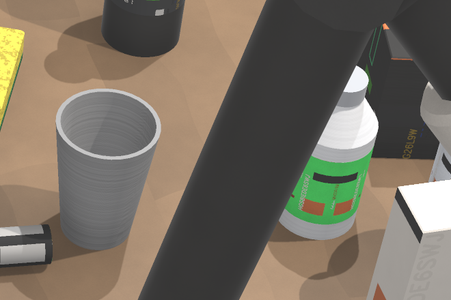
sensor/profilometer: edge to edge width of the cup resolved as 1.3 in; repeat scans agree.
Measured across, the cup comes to 1.3 in.
